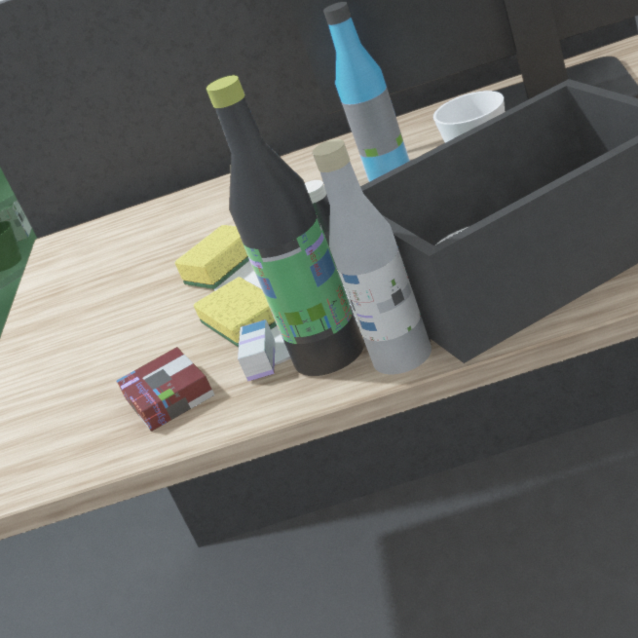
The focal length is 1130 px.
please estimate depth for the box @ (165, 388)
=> The box @ (165, 388) sits about 1157 millimetres away.
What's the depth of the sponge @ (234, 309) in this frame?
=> Depth: 1248 millimetres.
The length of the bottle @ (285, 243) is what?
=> Estimated 306 millimetres.
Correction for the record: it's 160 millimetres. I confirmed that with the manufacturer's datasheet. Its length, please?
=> That's given as 160 millimetres.
